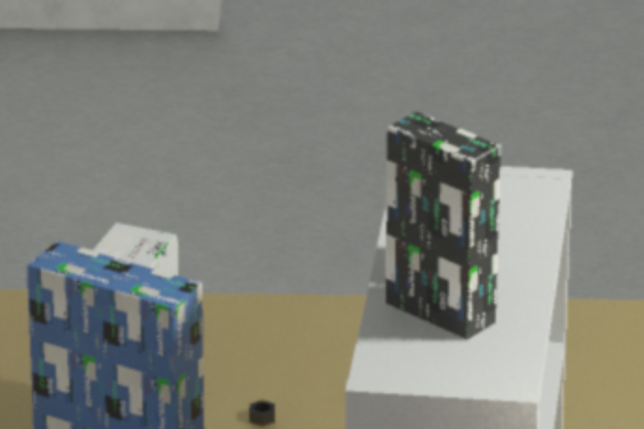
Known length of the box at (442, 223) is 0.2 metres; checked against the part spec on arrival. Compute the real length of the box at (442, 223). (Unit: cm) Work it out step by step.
Physical size = 20.0 cm (as stated)
No estimate is needed, so the answer is 20.0 cm.
